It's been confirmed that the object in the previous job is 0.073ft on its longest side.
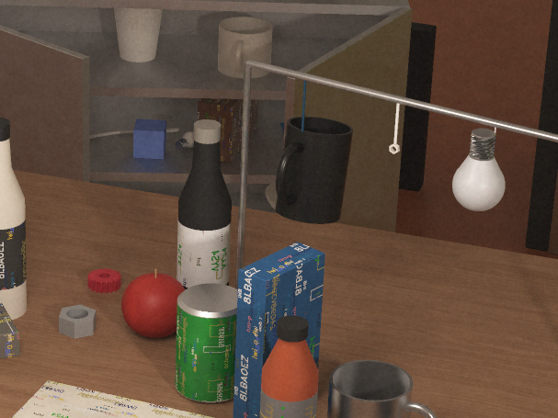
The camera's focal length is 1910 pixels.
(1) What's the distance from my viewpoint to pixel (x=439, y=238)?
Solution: 13.4ft
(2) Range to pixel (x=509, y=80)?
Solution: 16.3ft
